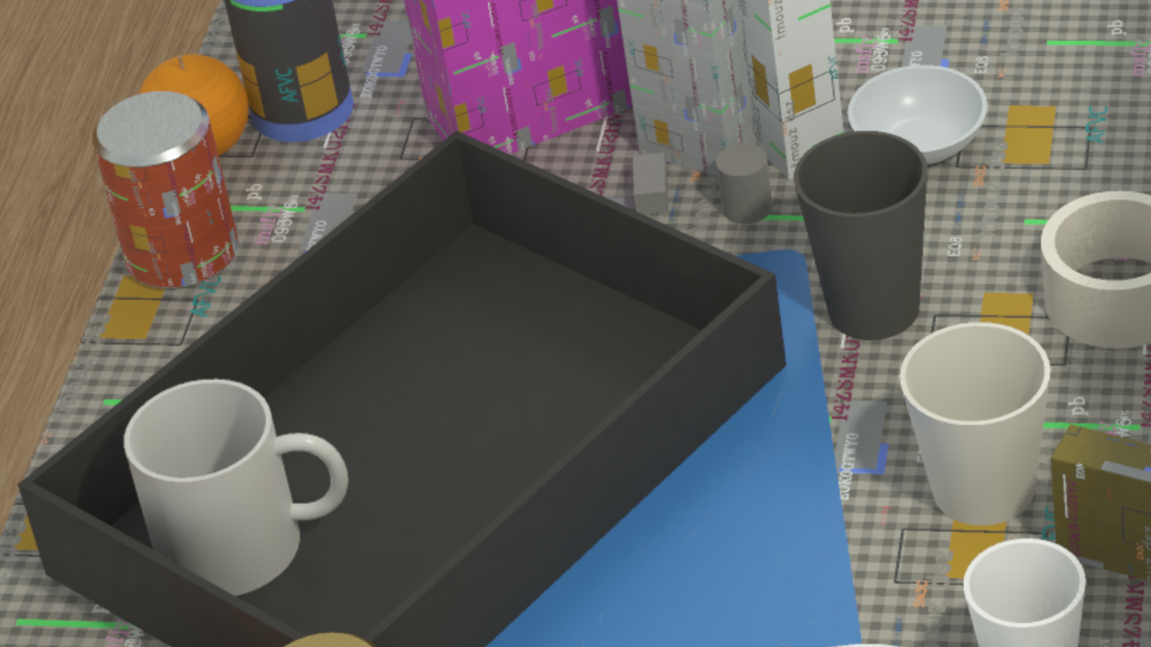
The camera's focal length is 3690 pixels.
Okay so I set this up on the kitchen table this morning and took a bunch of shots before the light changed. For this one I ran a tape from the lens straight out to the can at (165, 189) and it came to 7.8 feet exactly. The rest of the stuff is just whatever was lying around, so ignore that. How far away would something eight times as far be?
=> That would be 62.4 feet.
